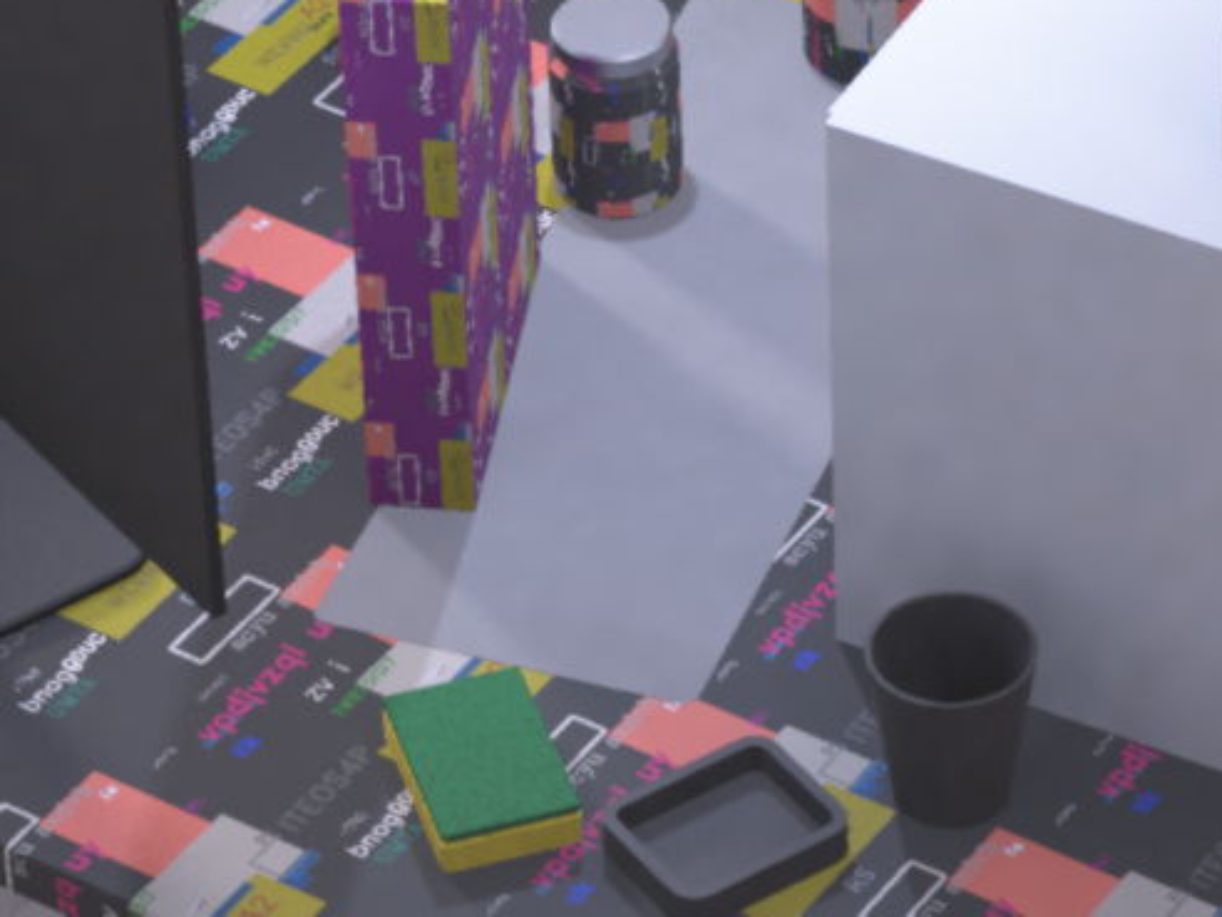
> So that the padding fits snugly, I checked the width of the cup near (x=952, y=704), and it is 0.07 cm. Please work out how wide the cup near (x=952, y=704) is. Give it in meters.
About 0.07 m, going by the photo. Is 0.07 cm a typo?
